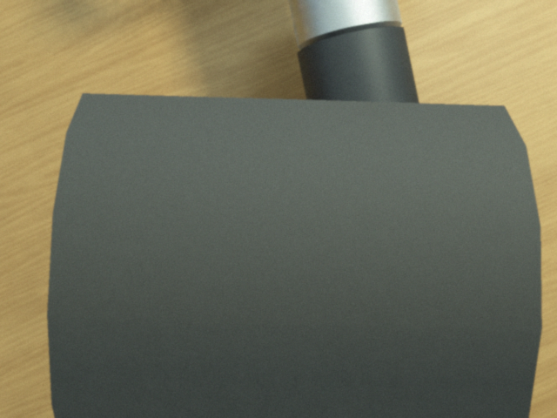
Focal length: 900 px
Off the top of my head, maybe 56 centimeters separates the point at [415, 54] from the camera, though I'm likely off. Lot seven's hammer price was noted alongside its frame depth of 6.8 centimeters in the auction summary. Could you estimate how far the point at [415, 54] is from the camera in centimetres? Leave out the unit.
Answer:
54.3
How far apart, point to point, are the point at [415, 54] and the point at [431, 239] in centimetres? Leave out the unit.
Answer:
41.2
